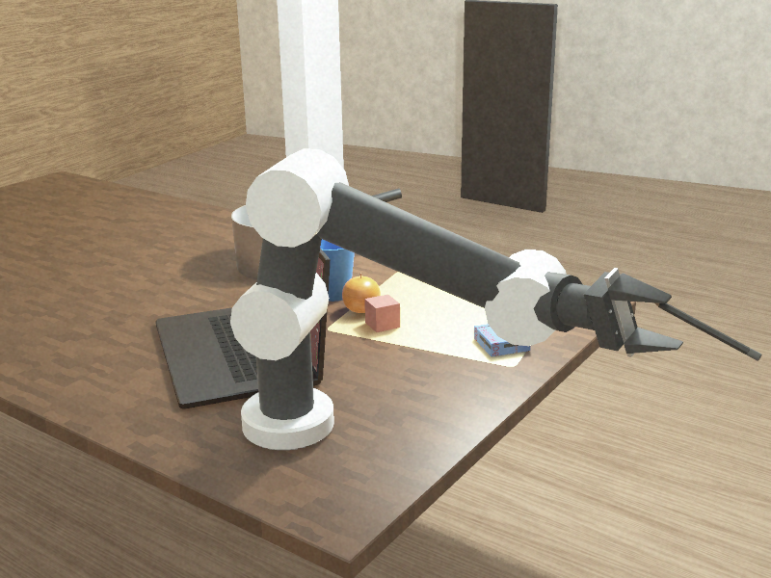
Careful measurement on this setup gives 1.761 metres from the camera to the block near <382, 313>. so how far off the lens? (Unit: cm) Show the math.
Depth ≈ 176.1 cm, as given
So the depth is 176.1 cm.
